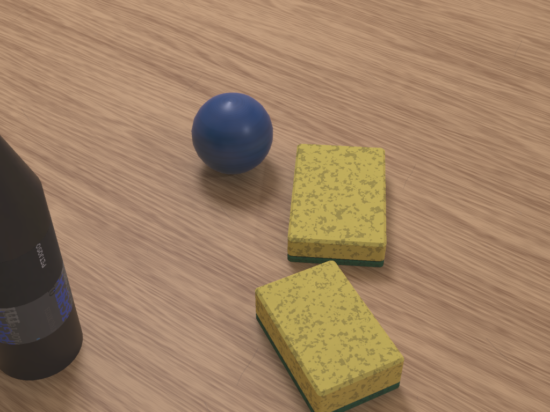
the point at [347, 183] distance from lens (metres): 0.639
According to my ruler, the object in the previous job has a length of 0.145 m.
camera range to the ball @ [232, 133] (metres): 0.638
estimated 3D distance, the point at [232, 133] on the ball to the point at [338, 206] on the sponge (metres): 0.101
